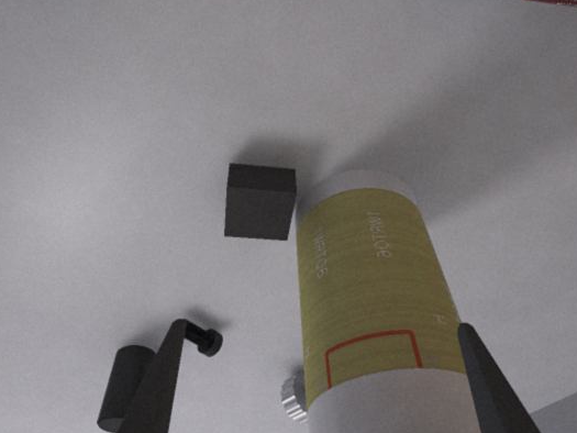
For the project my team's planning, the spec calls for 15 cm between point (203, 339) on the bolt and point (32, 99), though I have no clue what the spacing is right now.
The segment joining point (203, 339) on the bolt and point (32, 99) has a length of 18.9 cm.
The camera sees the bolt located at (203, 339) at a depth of 30.6 cm.
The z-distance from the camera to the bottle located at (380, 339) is 15.1 cm.
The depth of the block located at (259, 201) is 20.9 cm.
